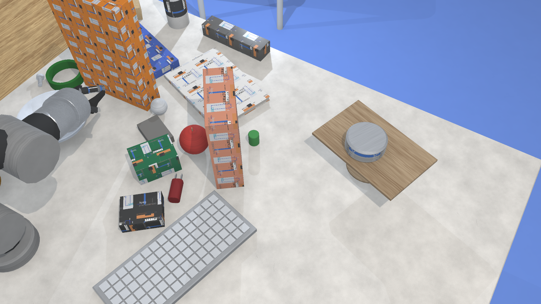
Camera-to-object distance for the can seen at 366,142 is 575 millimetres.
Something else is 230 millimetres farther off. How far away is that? 805 millimetres
